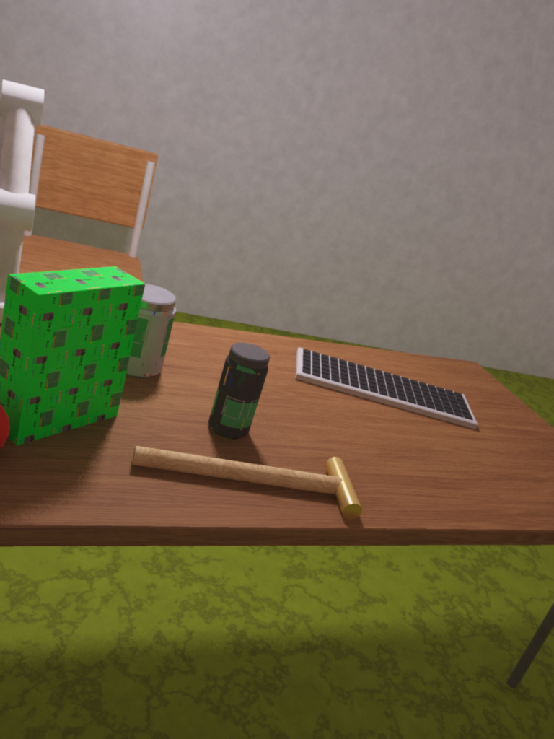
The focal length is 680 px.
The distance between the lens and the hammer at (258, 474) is 36.1 inches.
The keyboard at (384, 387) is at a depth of 51.6 inches.
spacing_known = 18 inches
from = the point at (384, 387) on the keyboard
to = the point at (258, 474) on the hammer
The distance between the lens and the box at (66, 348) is 32.4 inches.
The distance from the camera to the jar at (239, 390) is 37.4 inches.
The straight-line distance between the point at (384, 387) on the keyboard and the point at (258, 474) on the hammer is 18 inches.
